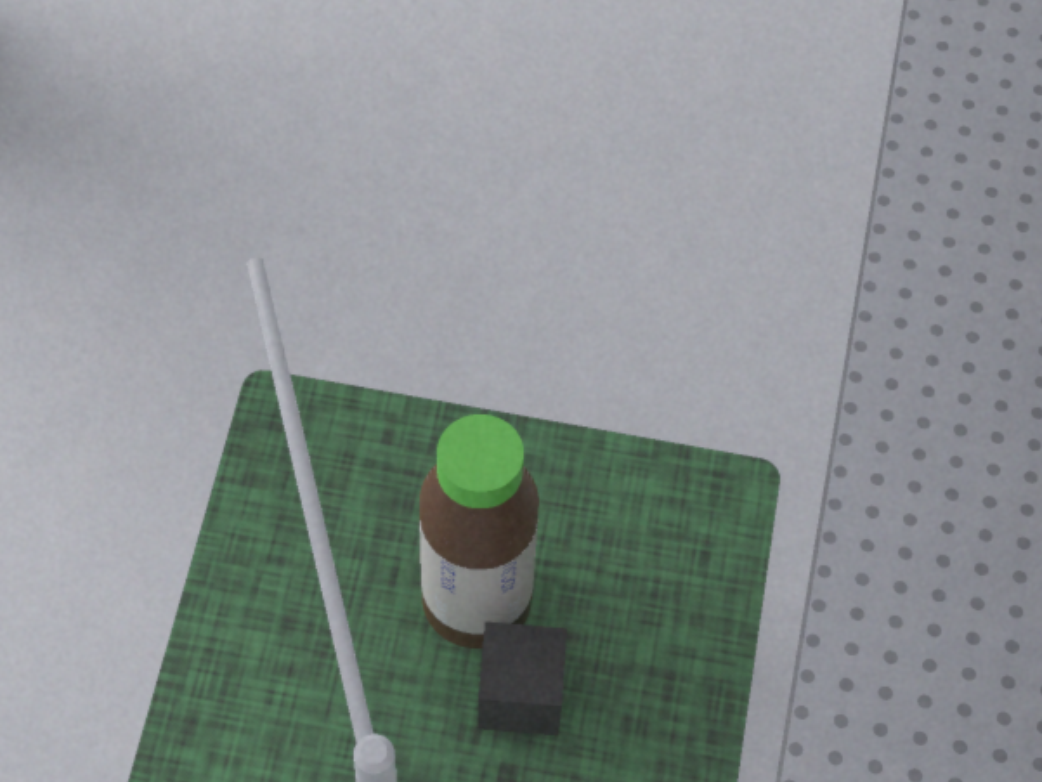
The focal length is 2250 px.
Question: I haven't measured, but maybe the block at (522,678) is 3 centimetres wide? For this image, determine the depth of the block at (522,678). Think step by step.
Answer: Real span ≈ 3.1 cm
Edge pixels: (480, 675), (563, 682)
Span in the image = √((563 − 480)² + (682 − 675)²) = 83 px
Depth = focal length × real span ÷ span in the image = 2250 × 3.1 ÷ 83 = 84.0 cm
